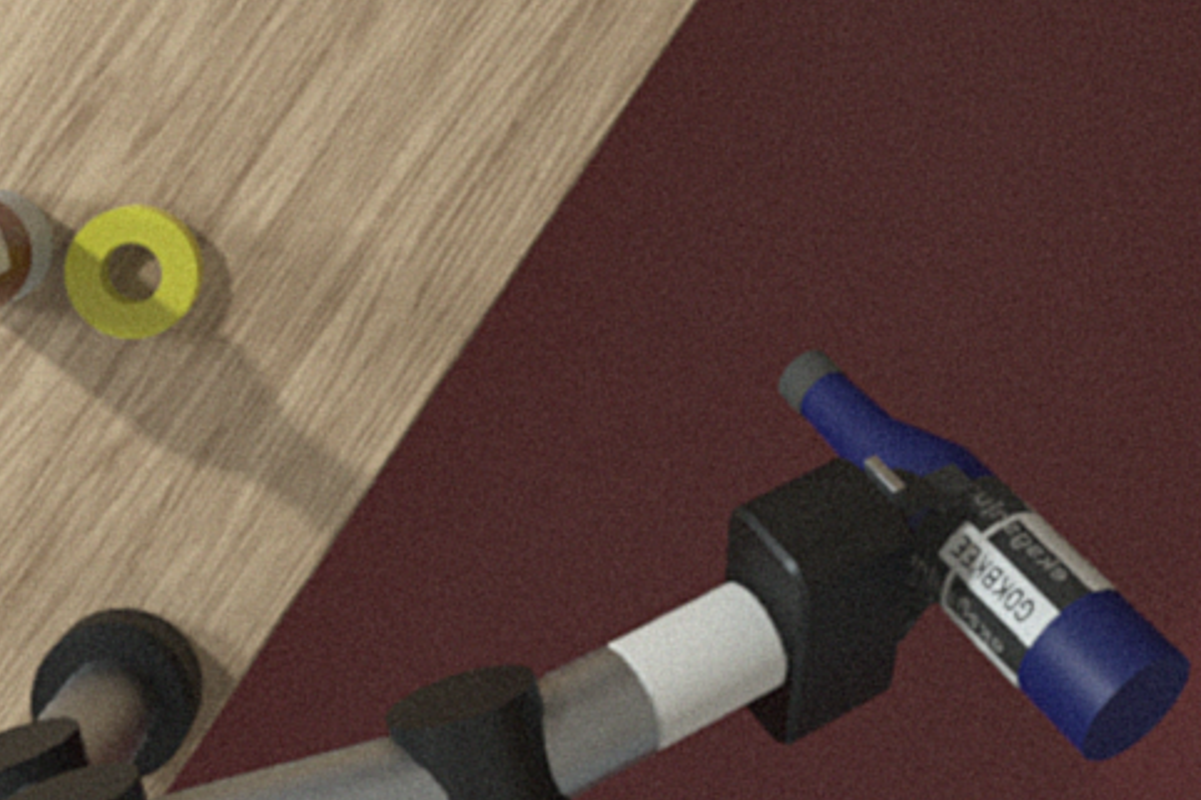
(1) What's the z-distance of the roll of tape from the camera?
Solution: 101 cm
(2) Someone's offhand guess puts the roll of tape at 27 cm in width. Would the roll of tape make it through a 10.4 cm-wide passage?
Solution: Yes
